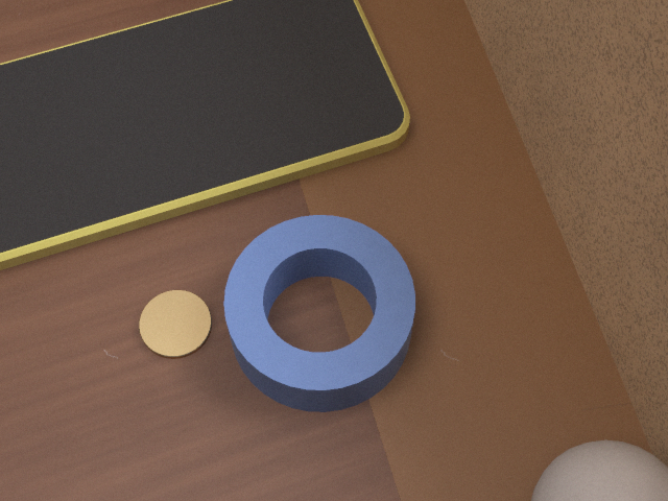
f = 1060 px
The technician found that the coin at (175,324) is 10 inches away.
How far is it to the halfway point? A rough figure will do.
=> 5 inches
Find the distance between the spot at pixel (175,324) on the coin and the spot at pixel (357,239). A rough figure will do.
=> ~2 inches
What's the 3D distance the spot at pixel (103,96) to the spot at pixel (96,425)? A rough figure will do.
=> ~3 inches
